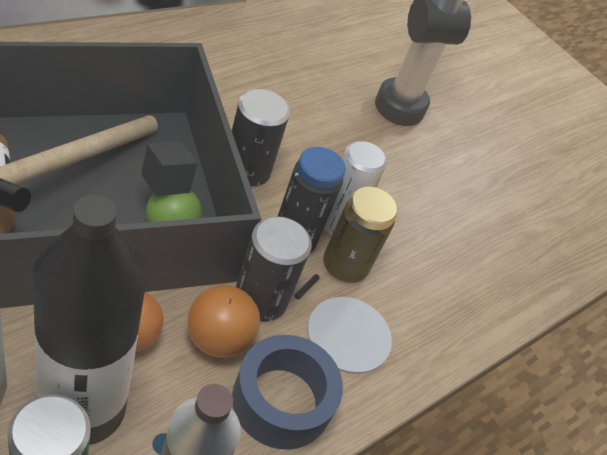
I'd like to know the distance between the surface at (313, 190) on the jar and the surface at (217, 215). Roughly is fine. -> approx. 16 cm
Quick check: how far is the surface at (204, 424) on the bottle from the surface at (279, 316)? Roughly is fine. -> approx. 28 cm
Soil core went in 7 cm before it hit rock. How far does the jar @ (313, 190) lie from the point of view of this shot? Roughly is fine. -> approx. 88 cm
